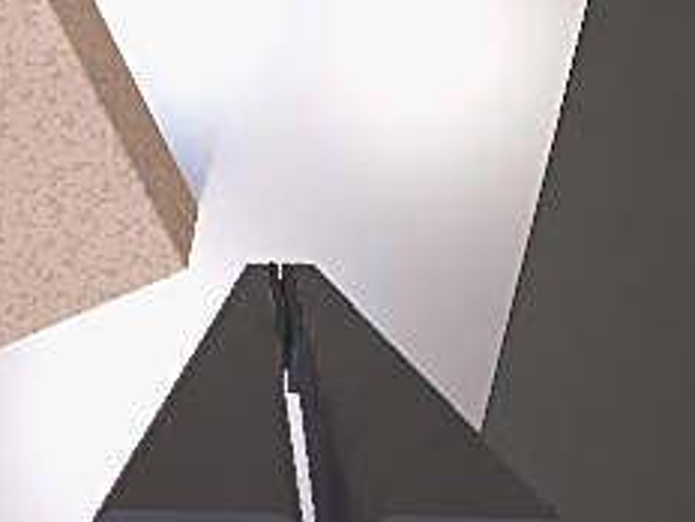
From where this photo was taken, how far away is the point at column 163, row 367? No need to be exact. roughly 25 centimeters
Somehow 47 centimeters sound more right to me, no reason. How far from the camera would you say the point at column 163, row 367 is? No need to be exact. roughly 25 centimeters
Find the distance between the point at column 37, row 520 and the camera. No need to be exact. roughly 27 centimeters
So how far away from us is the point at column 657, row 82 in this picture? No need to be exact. roughly 102 centimeters
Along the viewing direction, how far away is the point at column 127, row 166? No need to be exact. roughly 16 centimeters
